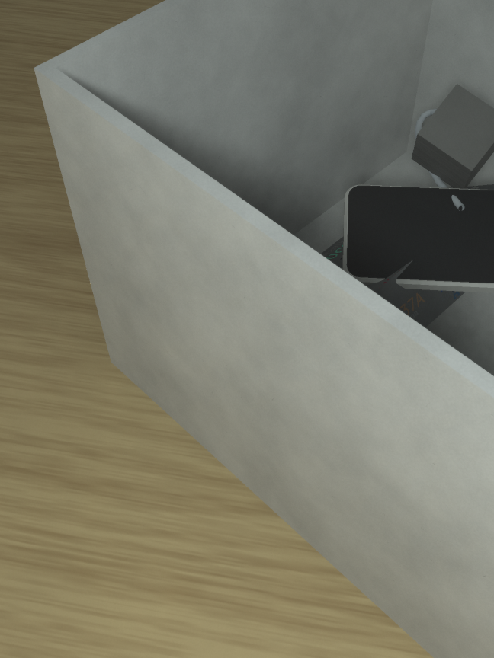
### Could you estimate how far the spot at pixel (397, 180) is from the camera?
Depth: 0.629 m.

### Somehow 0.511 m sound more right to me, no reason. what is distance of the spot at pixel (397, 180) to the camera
Somewhere near 0.629 m.

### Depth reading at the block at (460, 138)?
About 0.467 m from the camera.

